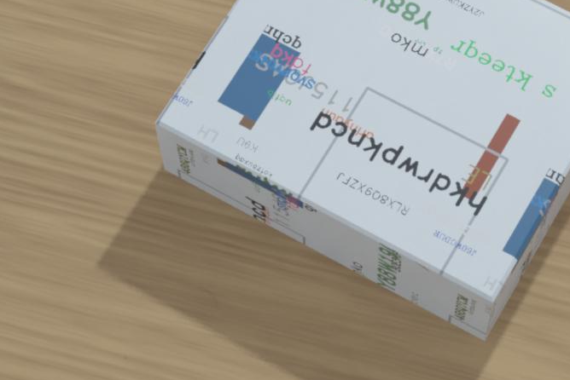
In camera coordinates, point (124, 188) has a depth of 45.5 centimeters.
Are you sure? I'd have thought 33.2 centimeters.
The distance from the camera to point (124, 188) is 45.5 centimeters.
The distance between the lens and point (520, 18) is 43.8 centimeters.
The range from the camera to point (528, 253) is 43.2 centimeters.
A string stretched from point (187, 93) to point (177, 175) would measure 2.8 centimeters.
